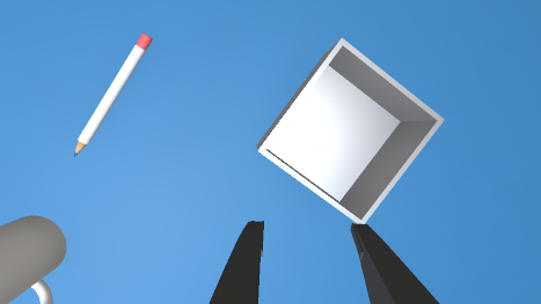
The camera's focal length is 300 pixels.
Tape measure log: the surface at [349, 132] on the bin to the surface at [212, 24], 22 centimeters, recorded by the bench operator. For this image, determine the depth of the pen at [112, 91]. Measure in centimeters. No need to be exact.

36

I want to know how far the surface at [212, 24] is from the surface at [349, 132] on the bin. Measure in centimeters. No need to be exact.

22

